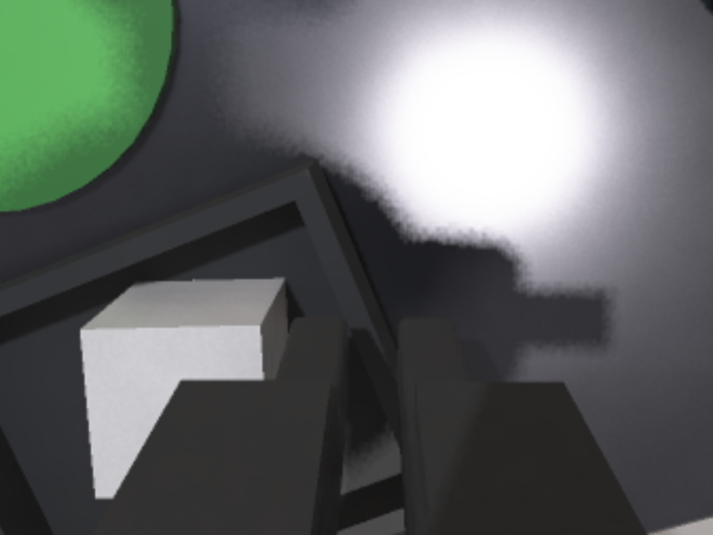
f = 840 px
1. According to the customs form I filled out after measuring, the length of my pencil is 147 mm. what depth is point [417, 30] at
about 183 mm
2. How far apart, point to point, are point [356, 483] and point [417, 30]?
about 108 mm
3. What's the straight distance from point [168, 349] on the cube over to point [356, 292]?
about 40 mm
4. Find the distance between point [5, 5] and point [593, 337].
about 153 mm
